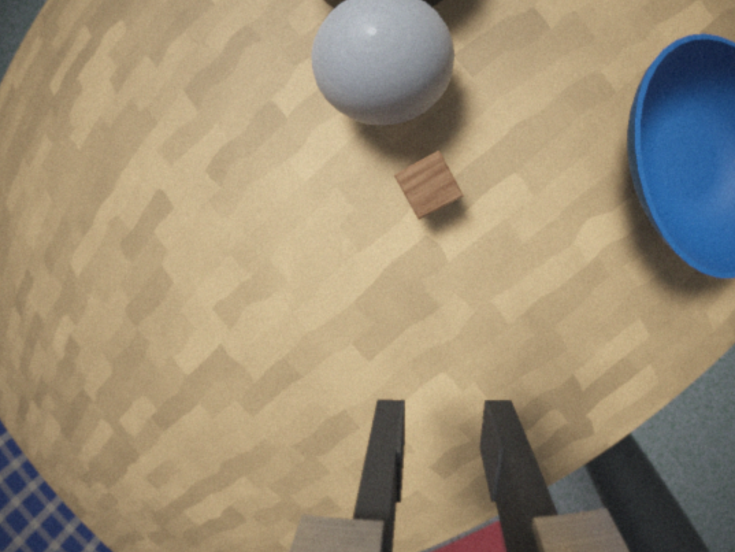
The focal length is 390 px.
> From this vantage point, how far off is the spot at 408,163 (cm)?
20.4
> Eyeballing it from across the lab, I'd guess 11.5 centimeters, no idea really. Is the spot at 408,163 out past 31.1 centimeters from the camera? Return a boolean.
False
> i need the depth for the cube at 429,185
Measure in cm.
18.1
